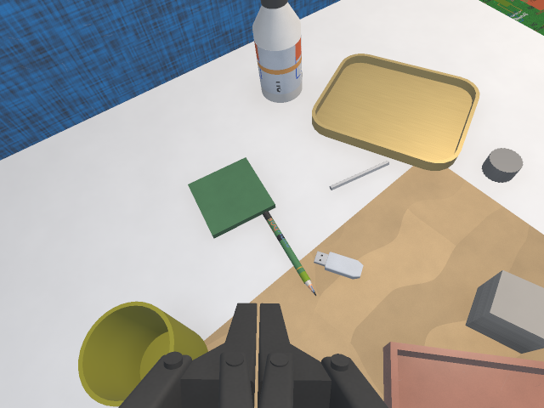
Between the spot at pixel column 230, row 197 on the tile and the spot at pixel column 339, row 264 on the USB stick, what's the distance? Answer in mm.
142
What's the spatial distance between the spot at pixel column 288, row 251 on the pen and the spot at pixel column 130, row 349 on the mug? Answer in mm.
168
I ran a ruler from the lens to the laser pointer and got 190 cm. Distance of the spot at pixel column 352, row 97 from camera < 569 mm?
yep
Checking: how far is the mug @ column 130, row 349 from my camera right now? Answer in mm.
298
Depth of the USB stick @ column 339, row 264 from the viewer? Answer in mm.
344
